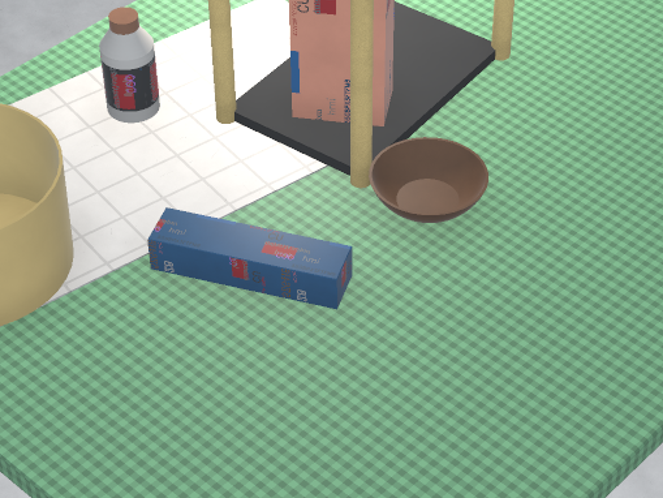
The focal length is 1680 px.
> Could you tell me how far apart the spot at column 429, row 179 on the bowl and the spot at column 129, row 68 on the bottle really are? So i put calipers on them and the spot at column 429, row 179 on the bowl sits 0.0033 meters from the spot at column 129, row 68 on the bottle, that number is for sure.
Roughly 0.3 meters. The 0.0033 meters figure must have the wrong number or unit.
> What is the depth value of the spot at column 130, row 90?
approx. 1.7 meters
